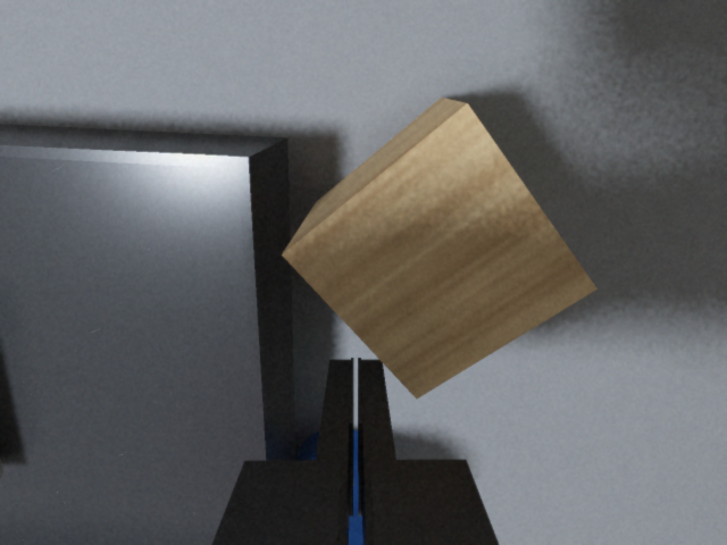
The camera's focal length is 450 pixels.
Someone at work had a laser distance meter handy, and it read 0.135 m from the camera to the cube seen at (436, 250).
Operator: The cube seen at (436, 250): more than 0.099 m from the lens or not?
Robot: Yep
